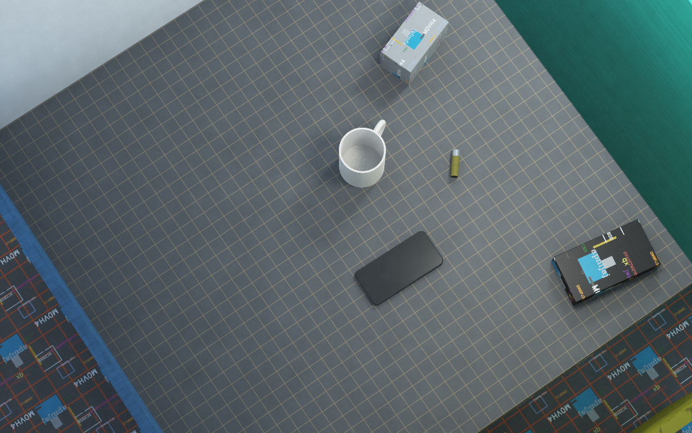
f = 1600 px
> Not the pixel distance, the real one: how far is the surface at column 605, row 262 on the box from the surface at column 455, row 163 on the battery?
1.1 ft
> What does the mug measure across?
0.3 ft
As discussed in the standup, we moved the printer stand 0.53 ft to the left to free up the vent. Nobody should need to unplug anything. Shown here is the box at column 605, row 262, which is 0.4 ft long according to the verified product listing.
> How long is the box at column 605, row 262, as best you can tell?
0.4 ft
